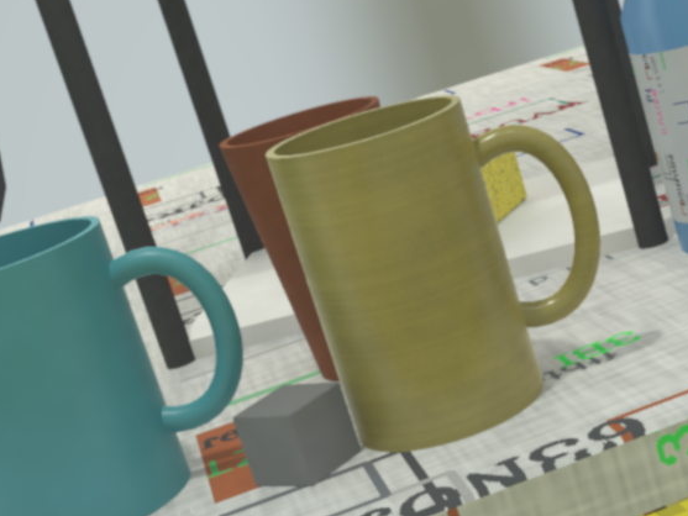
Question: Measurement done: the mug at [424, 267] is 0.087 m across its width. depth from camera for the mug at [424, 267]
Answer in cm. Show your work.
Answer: Physical size ≈ 8.7 cm (given)
Edges: (316, 307), (597, 215)
Size in the image = √((597 - 316)² + (307 - 215)²) = 296 px
Focal length ≈ 1620 px
Distance from the camera = focal length · physical size / size in the image = 1620 · 8.7 / 296 = 47.6 cm
